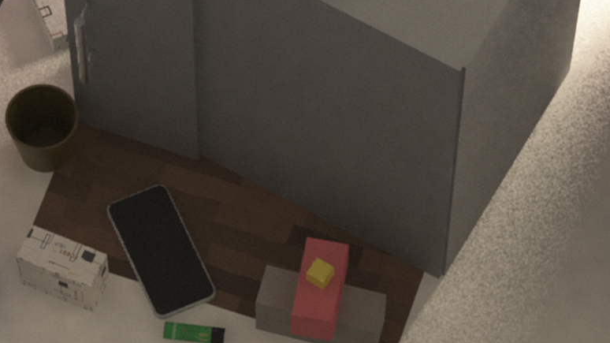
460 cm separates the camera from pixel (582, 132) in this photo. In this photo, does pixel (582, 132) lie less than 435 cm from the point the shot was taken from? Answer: No
